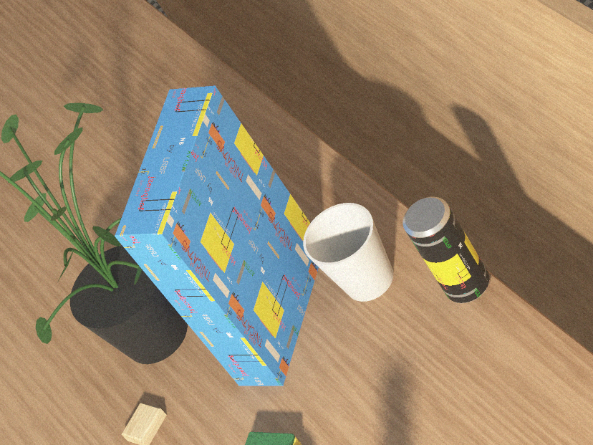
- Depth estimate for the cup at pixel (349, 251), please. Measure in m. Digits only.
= 2.12
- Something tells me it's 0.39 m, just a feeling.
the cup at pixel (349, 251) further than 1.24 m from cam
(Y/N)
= Y
